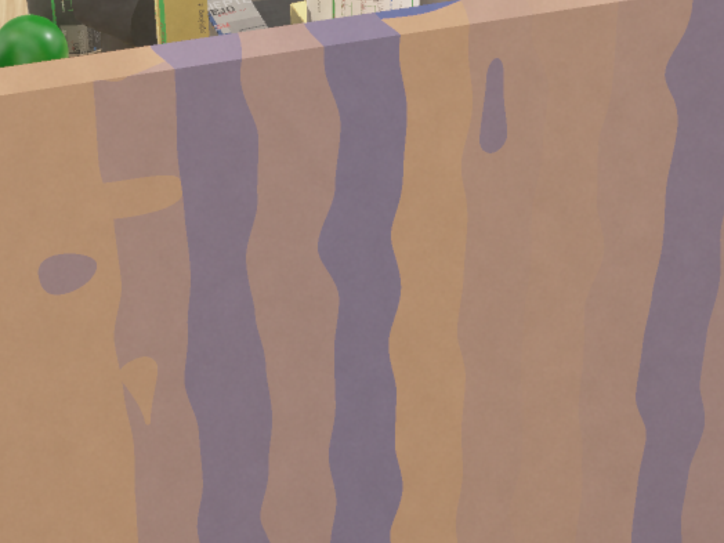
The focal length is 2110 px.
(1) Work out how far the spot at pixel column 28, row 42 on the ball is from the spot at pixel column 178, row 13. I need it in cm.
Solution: ~21 centimeters
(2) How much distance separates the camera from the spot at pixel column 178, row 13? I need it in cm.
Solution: ~150.9 centimeters
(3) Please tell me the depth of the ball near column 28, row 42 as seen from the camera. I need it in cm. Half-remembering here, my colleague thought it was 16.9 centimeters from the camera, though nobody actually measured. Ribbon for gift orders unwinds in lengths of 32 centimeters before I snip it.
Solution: ~167.2 centimeters
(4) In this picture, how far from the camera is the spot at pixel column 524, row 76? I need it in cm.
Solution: ~93 centimeters
